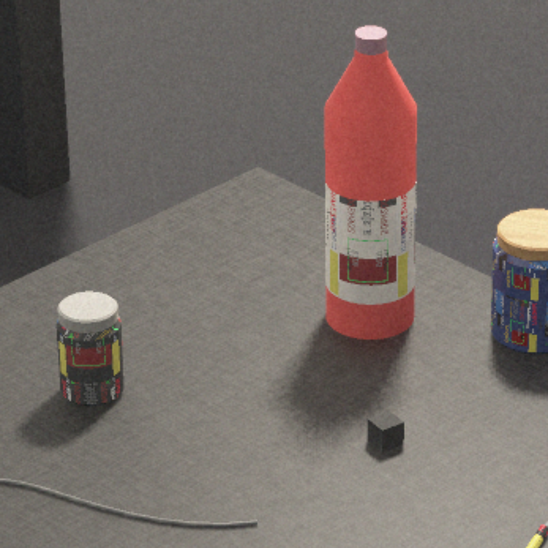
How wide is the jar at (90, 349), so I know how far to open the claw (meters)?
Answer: 0.06
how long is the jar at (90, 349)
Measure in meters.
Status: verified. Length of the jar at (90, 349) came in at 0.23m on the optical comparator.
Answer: 0.23
